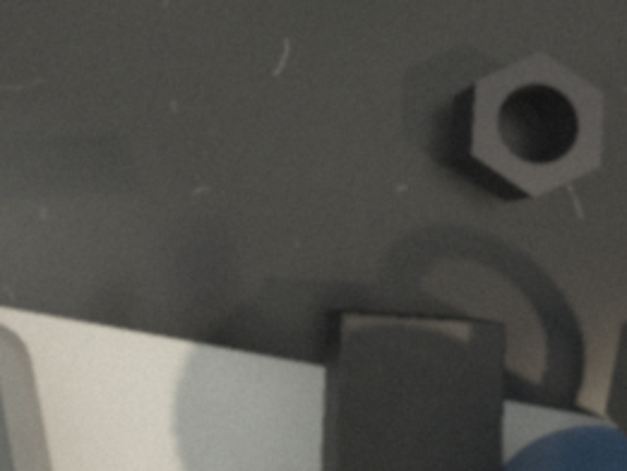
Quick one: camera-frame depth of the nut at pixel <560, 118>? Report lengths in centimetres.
24.2
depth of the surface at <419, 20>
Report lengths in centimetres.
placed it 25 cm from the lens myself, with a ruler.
25
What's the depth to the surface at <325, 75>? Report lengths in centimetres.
24.4
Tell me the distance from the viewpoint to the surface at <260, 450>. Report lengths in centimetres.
23.8
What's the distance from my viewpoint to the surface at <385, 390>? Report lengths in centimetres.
21.7
